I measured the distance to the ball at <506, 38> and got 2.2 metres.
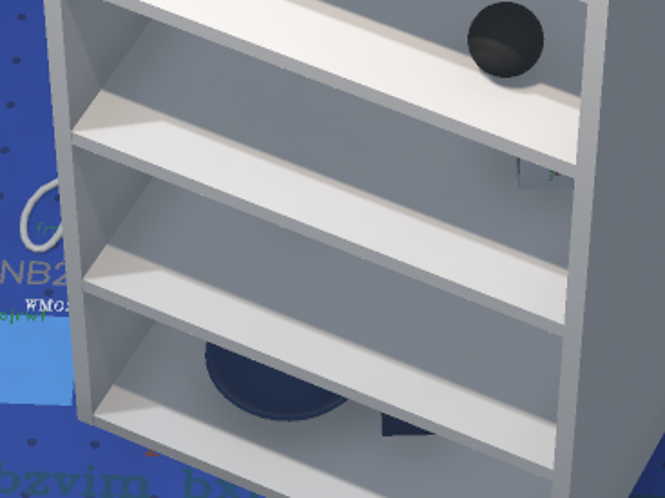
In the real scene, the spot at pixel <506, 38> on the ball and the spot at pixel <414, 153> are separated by 0.2 metres, point to point.
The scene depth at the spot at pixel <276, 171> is 2.38 metres.
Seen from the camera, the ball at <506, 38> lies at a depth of 2.2 metres.
